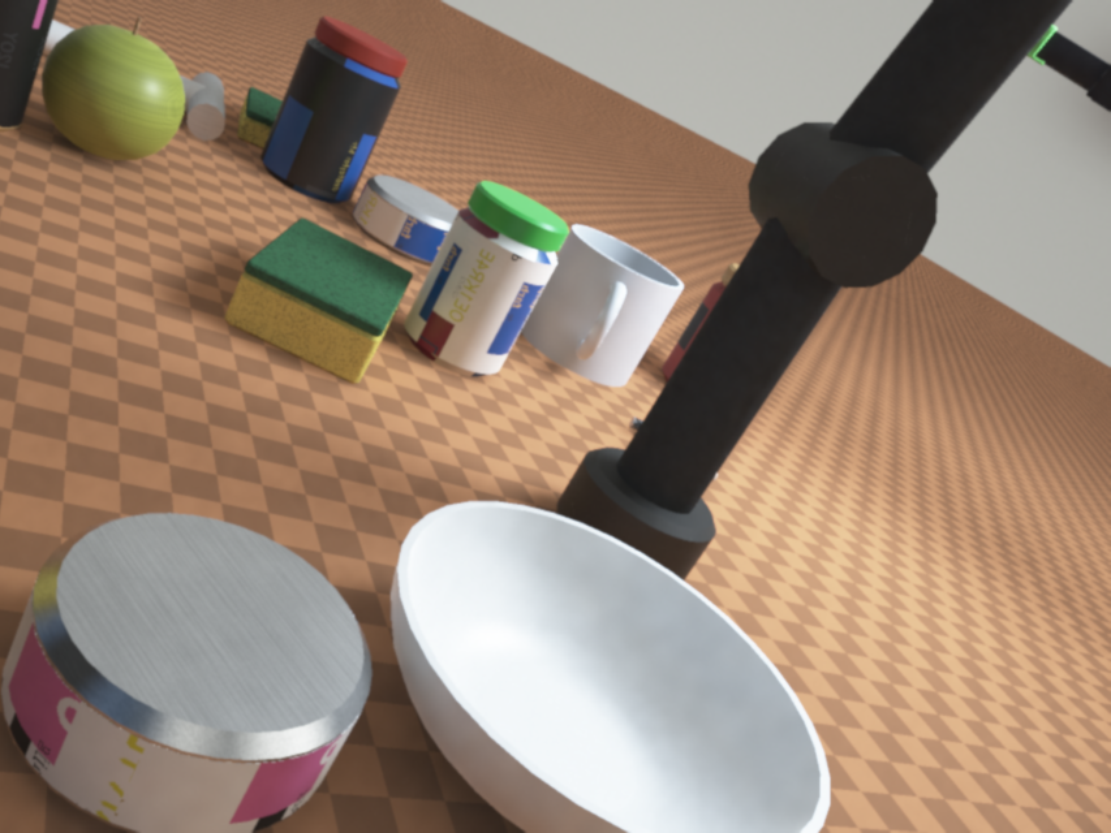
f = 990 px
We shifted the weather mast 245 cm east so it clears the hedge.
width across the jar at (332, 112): 7 cm
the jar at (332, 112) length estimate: 12 cm
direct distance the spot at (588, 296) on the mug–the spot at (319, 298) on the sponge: 24 cm
